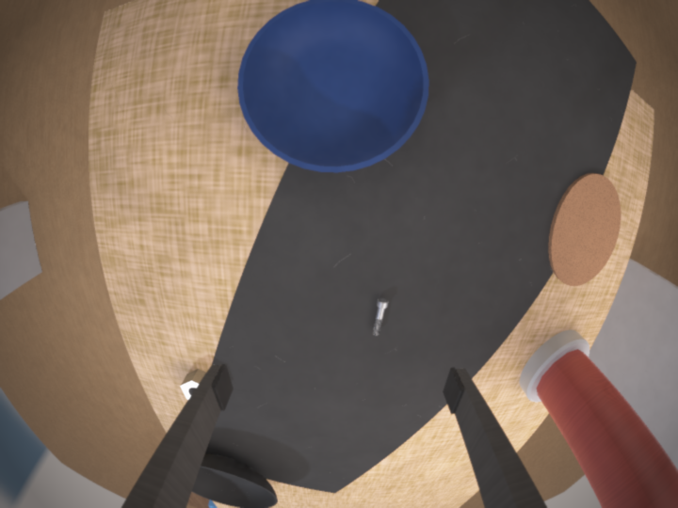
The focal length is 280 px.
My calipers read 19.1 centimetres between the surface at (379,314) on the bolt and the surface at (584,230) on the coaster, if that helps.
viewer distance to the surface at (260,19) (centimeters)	12.9
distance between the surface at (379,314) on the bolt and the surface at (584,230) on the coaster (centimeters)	19.1
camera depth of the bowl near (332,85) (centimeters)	14.3
